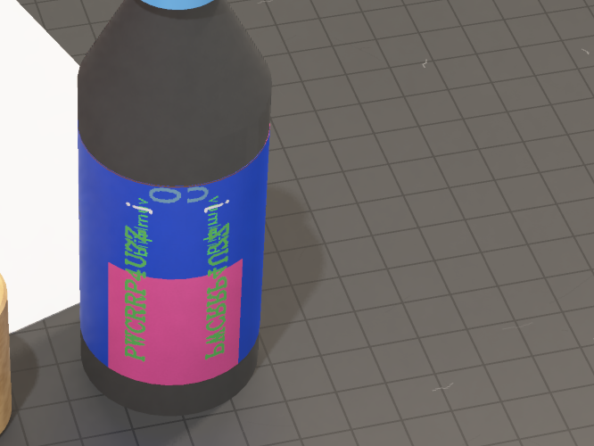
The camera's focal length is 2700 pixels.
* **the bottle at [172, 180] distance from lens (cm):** 82.8
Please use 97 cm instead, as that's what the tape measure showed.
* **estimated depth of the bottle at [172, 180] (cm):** 97
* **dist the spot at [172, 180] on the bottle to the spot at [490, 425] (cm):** 17.7
